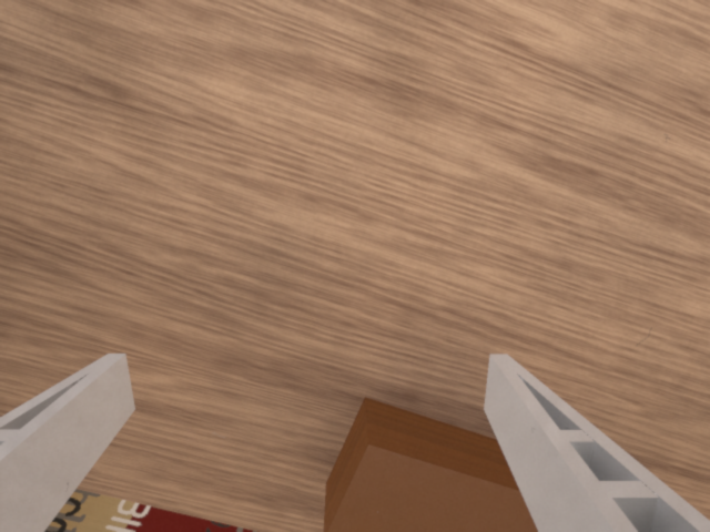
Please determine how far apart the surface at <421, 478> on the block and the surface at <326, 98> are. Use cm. 13.5 centimetres
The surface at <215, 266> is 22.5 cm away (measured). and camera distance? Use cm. 22.5 centimetres
